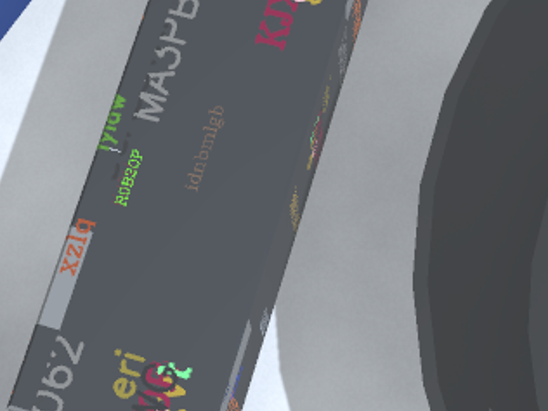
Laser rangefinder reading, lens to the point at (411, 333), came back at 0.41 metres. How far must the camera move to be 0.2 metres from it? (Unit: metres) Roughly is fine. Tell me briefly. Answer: That would be 0.21 metres.
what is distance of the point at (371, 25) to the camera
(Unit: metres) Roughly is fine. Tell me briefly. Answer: That's 0.44 metres.
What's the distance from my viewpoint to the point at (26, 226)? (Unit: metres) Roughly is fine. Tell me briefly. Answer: The camera is 0.42 metres from the point at (26, 226).
